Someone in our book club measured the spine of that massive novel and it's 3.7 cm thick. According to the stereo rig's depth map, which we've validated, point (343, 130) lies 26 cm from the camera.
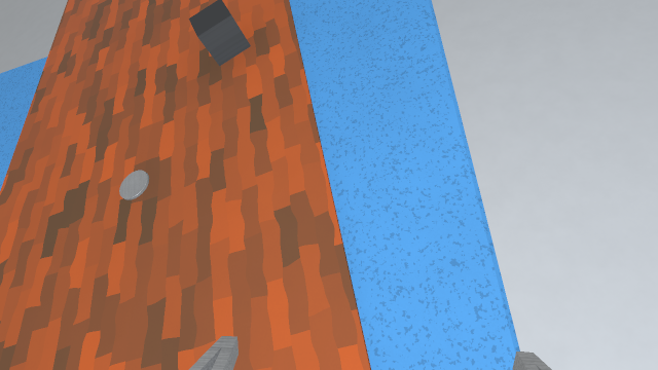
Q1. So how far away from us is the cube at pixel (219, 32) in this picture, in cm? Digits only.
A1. 31.7

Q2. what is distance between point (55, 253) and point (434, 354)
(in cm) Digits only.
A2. 27.5

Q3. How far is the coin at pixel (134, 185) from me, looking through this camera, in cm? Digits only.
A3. 29.4

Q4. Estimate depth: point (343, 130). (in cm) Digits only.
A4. 26

